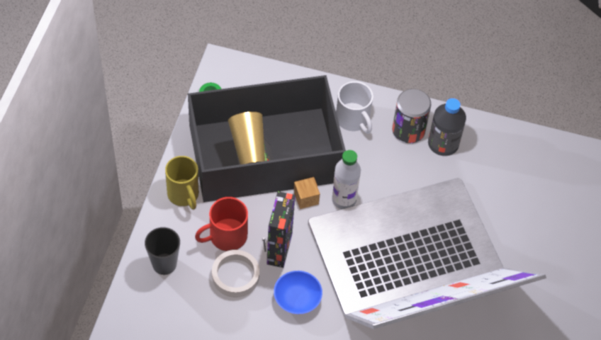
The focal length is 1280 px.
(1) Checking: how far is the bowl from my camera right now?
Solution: around 8.5 feet
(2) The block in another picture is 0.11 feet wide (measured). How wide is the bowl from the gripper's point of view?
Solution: around 0.3 feet
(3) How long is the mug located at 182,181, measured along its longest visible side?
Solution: around 0.4 feet
